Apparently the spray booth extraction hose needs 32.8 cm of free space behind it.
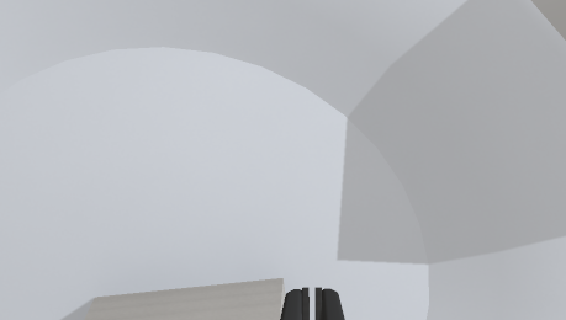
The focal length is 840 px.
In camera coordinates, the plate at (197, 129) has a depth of 21.1 cm.
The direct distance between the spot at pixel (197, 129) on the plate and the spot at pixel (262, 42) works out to 2.9 cm.
